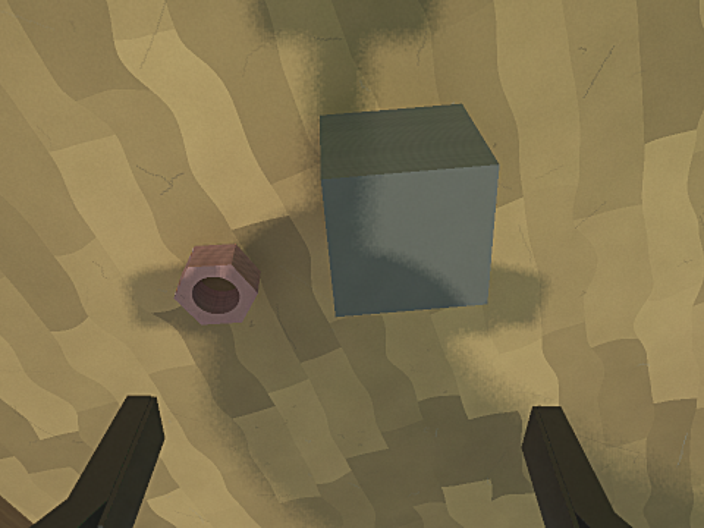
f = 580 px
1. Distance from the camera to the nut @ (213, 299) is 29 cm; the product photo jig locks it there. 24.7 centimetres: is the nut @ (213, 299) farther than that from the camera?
yes
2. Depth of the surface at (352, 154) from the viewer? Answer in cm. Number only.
21.2
